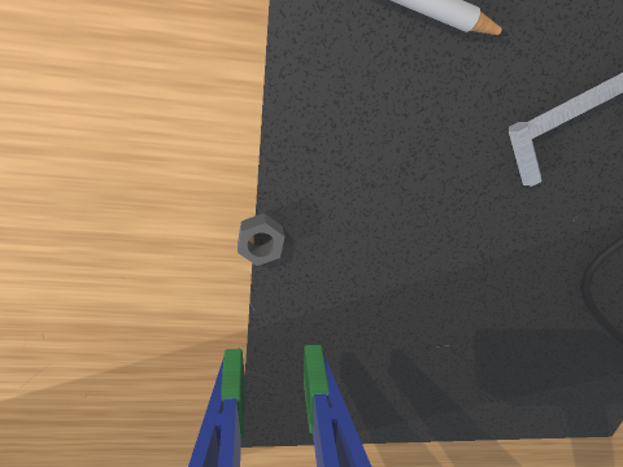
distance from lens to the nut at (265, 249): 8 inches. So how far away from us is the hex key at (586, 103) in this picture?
8 inches
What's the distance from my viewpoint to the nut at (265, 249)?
8 inches
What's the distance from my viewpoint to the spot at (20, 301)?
8 inches
